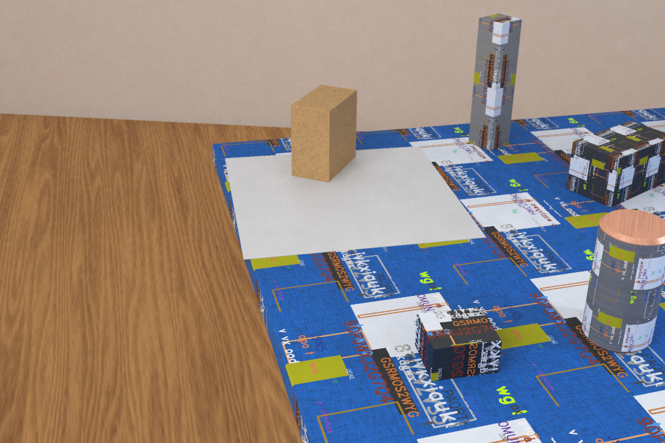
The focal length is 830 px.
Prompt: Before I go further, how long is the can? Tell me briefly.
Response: The overall length of the can works out to 13.3 centimeters.

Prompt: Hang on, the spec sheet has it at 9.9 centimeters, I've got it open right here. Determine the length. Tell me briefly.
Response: The overall length of the can works out to 9.9 centimeters.

